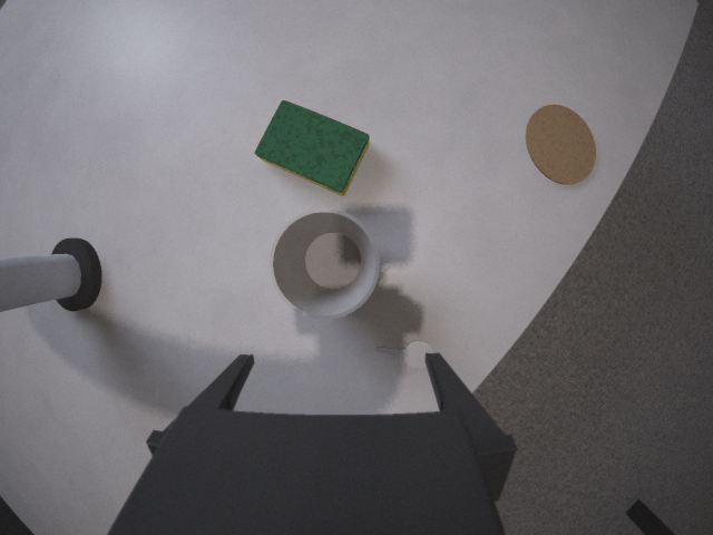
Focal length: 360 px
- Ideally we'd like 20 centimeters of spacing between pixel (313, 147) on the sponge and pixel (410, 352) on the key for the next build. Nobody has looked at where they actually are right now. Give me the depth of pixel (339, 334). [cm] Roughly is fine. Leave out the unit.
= 35
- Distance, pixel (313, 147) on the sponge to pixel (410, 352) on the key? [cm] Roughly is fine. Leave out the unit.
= 22
